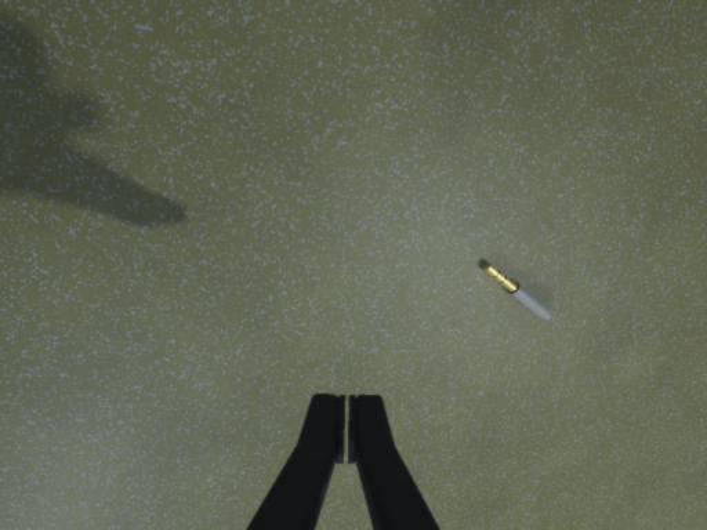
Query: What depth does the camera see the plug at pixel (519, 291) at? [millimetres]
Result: 267 millimetres
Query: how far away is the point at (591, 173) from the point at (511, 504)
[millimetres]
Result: 301 millimetres
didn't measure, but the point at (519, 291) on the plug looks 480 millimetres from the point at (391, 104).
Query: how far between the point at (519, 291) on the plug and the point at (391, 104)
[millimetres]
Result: 152 millimetres
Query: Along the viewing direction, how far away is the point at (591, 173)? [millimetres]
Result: 260 millimetres
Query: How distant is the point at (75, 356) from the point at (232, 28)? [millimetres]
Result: 197 millimetres
